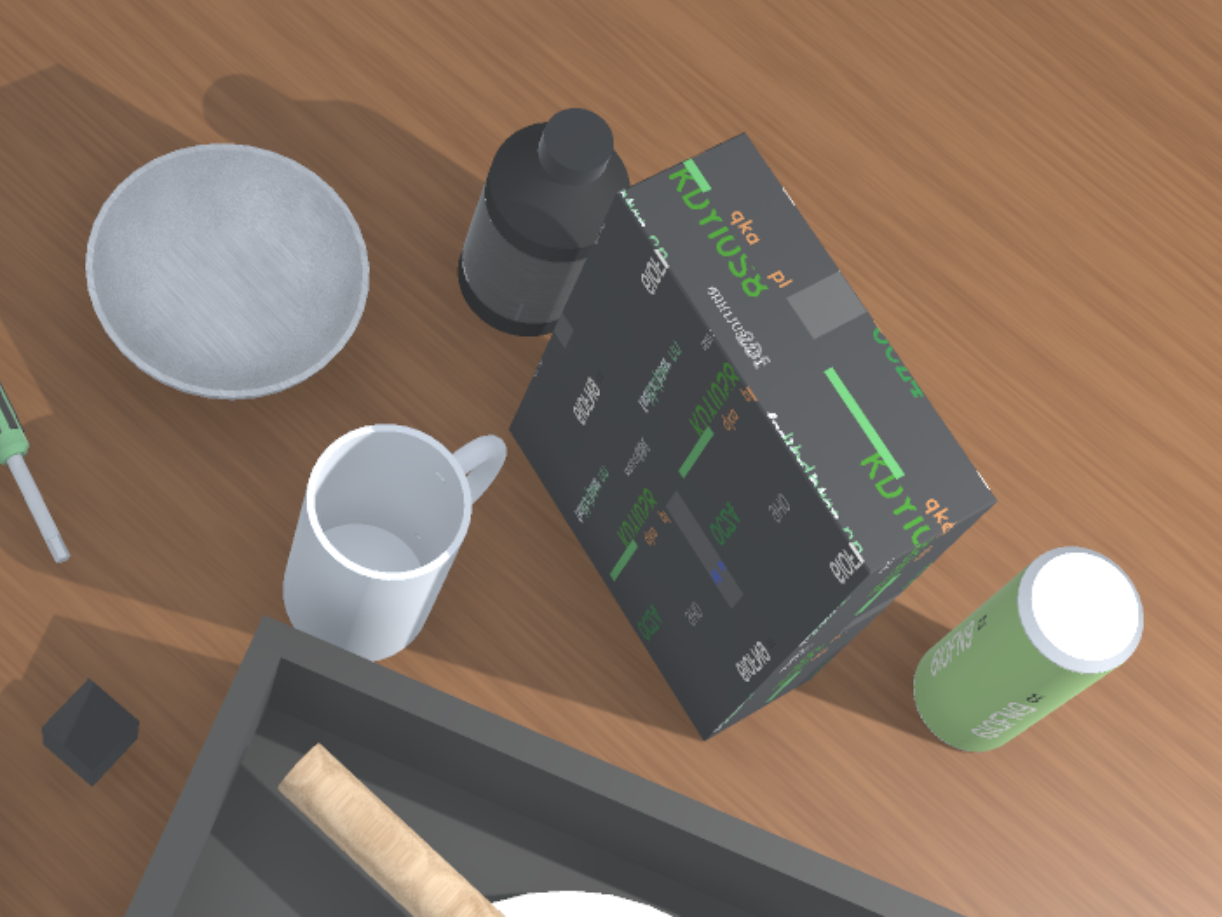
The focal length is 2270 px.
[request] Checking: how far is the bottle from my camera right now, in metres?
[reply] 0.971 m.
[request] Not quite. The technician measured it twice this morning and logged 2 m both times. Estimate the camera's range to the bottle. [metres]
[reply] 2 m.
